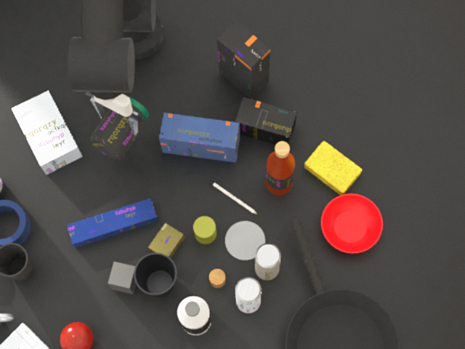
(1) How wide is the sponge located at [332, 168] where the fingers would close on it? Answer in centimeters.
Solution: approximately 8cm
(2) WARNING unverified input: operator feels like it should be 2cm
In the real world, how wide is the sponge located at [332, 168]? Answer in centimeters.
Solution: approximately 8cm
